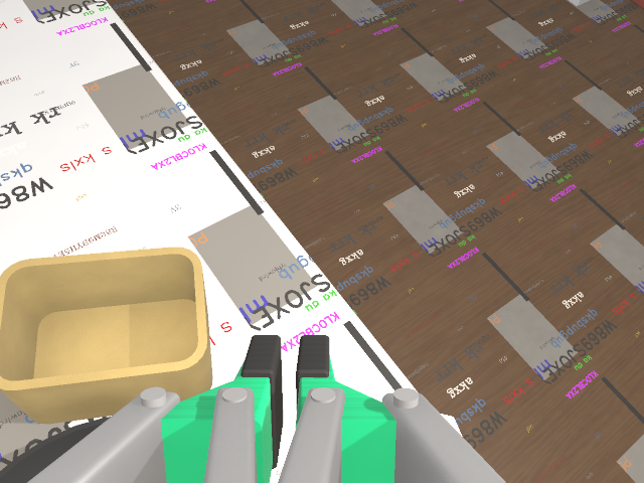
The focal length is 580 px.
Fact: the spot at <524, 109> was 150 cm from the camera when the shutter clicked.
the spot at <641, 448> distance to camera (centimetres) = 104.6
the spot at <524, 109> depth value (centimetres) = 150
